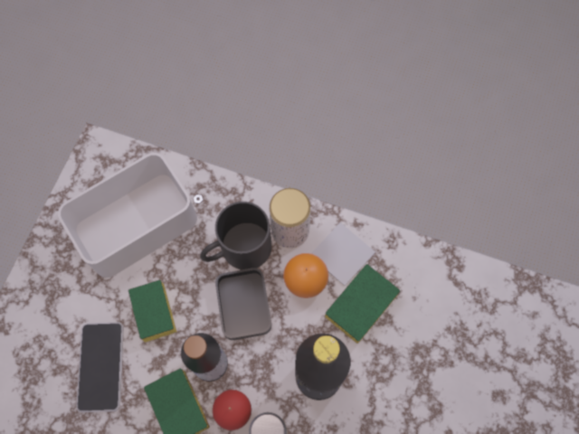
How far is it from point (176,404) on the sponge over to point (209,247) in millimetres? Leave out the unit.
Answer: 247
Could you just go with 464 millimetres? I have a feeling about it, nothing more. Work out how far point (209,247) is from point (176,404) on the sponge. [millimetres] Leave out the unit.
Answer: 247
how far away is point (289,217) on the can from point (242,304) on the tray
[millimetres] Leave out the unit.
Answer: 182
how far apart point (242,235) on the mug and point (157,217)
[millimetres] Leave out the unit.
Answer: 152
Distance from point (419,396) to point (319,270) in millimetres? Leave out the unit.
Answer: 256
